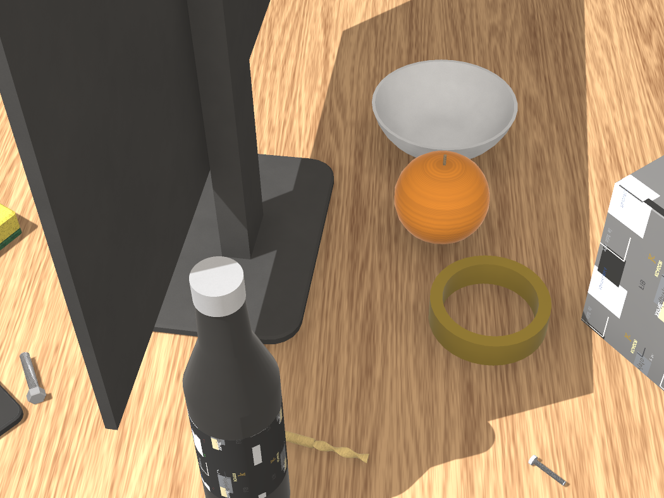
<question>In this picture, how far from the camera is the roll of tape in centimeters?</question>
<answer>78 cm</answer>
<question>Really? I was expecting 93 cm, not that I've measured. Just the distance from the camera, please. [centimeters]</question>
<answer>78 cm</answer>
